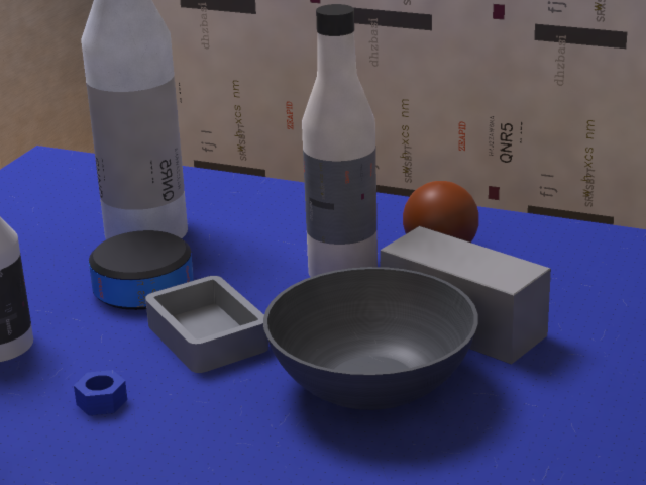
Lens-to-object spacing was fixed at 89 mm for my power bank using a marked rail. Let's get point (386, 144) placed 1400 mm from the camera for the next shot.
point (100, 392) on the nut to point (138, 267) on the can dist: 159 mm.
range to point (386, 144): 1561 mm.
